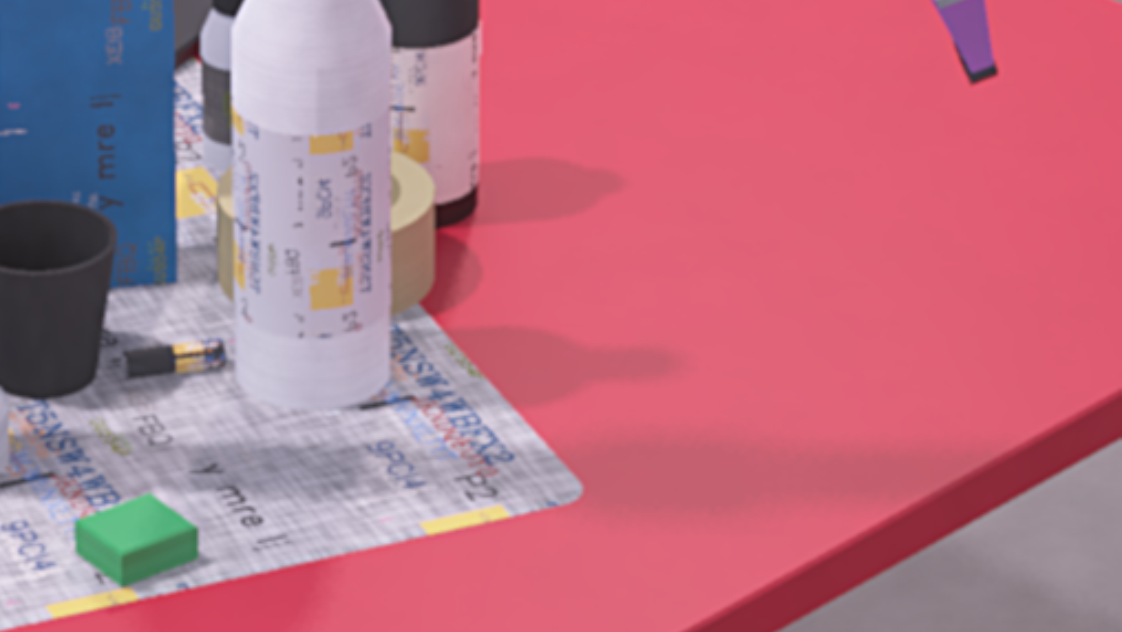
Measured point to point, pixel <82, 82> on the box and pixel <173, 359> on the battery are 0.15 m apart.
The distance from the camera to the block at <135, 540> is 2.84 m.
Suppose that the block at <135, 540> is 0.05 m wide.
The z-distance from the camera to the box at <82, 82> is 3.02 m.
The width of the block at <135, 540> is 0.05 m.
